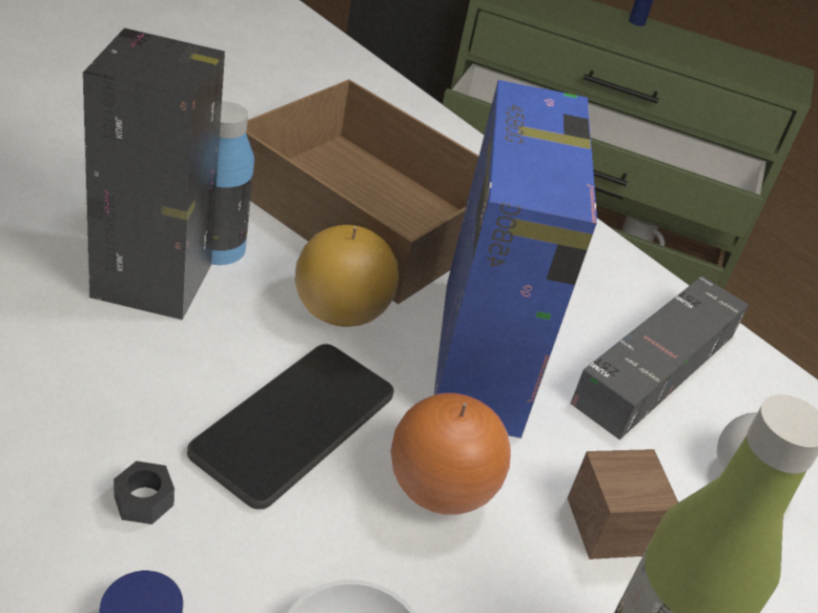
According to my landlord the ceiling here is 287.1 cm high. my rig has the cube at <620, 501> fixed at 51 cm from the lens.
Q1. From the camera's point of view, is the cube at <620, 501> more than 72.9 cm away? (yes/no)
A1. No

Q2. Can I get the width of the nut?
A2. 2.9 cm

